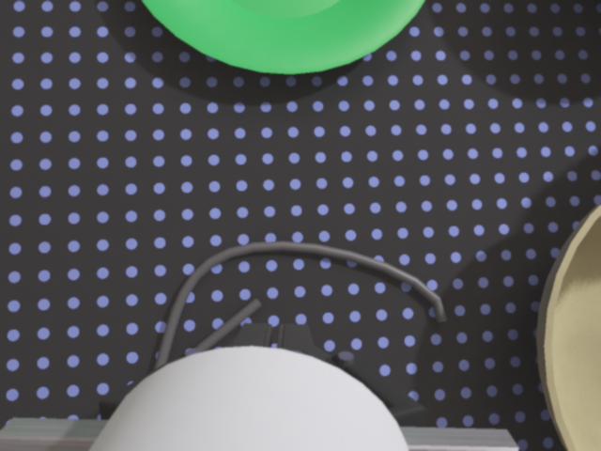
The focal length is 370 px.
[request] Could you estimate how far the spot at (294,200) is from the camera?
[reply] About 18.4 centimetres.
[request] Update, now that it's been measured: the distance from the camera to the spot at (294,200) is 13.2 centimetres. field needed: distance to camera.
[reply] Depth: 13.2 centimetres.
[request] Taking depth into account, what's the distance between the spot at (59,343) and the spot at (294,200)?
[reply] Straight line: 9.2 centimetres.
